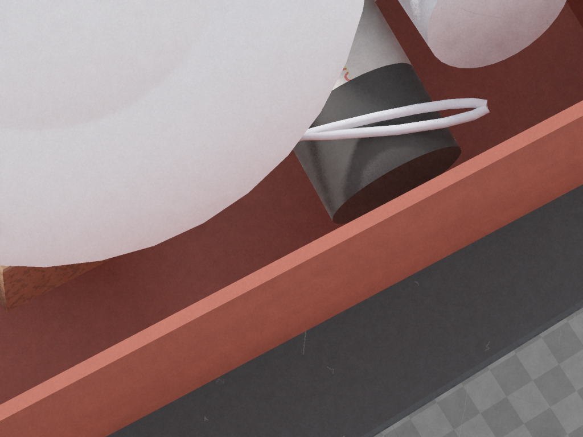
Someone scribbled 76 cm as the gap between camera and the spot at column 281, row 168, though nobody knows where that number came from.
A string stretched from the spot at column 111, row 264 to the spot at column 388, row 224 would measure 19 cm.
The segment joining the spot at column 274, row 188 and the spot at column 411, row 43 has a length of 9 cm.
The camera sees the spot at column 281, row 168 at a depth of 65 cm.
